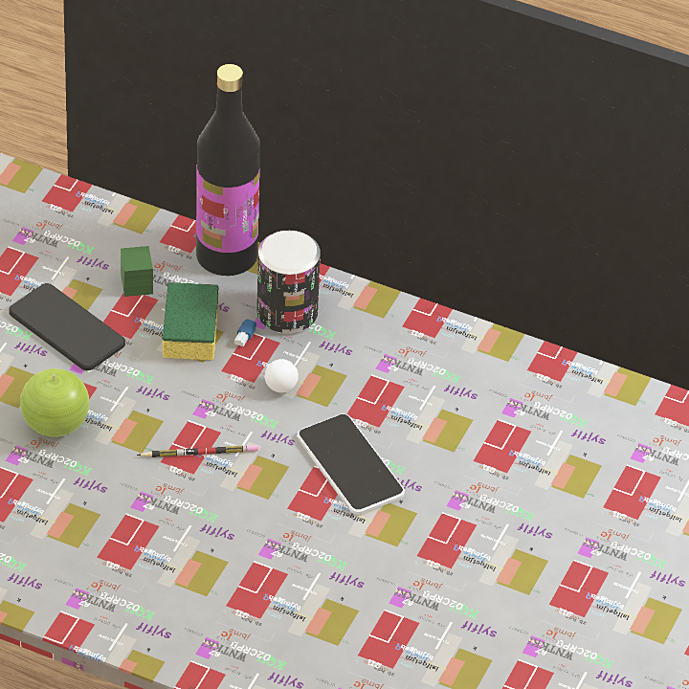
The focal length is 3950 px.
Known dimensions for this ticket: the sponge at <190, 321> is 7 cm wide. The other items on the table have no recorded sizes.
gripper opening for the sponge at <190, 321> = 7 cm
